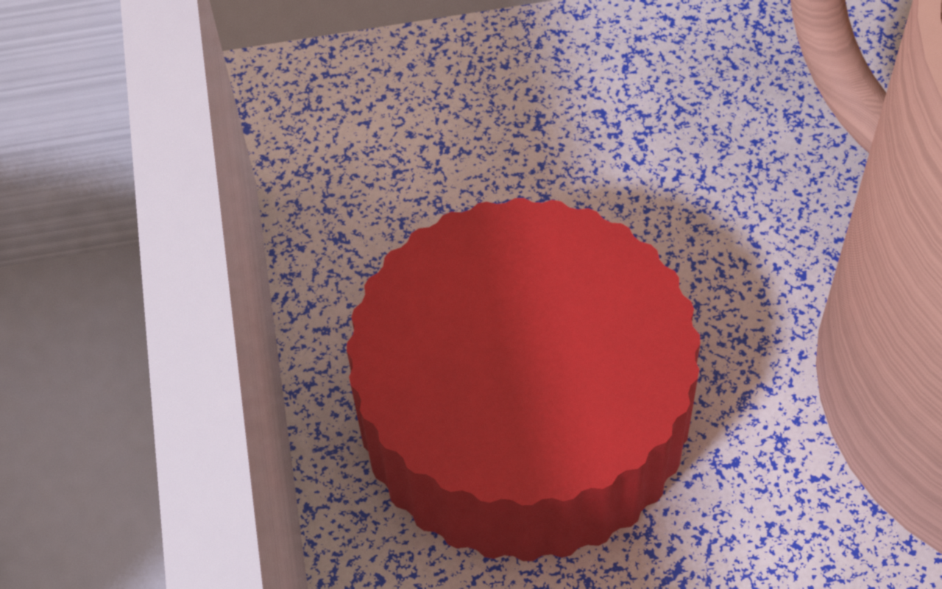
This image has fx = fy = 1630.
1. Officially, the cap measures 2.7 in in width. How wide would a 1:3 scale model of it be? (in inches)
0.9
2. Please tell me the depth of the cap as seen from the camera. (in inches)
12.7
